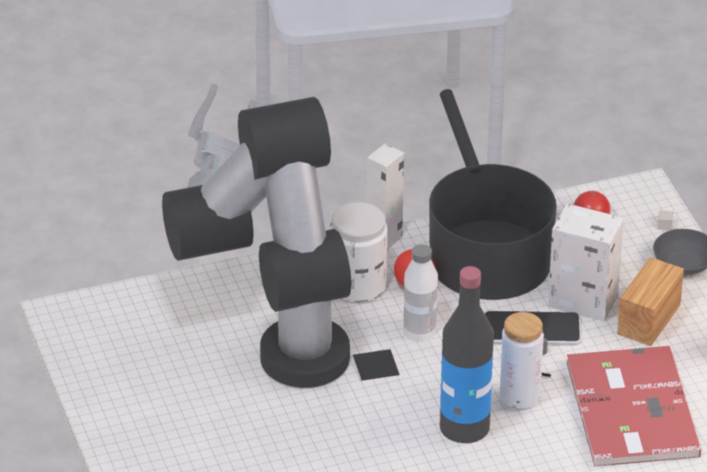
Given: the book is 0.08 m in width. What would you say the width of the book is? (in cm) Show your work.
Actual span ≈ 8.0 cm (from the question)
There's nothing to calculate: the width is 8.0 cm.
